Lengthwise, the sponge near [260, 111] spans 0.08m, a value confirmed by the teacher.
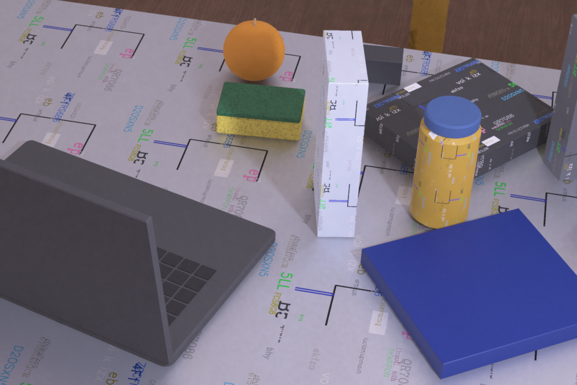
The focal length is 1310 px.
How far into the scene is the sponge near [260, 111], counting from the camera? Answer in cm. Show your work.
True size = 8.0 cm, as given
Endpoints: (218, 106), (303, 115)
Size in the image = √((303 − 218)² + (115 − 106)²) = 85 px
Depth = focal length × true size ÷ size in the image = 1310 × 8.0 ÷ 85 = 123.3 cm
